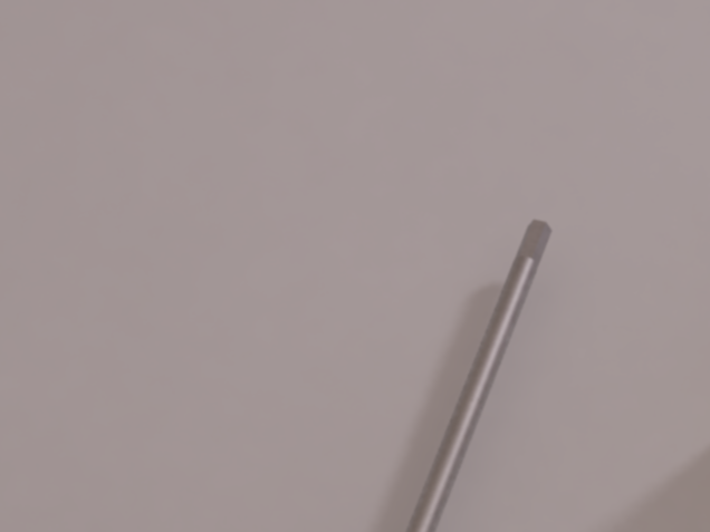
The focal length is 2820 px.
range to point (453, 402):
51 centimeters
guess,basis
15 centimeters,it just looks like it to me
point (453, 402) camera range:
51 centimeters
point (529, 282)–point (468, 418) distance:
3 centimeters
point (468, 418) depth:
49 centimeters
